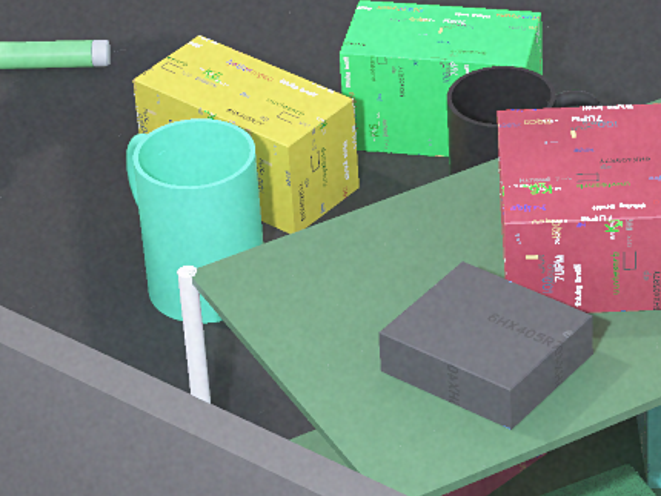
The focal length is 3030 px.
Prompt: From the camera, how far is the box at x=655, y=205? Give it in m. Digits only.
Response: 1.59

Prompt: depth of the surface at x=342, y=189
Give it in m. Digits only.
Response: 1.97

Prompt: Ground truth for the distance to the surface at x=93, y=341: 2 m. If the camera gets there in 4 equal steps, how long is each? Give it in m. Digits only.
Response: 0.5

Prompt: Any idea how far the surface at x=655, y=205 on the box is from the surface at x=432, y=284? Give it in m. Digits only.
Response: 0.15

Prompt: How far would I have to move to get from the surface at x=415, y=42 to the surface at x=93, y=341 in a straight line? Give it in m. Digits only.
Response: 0.32

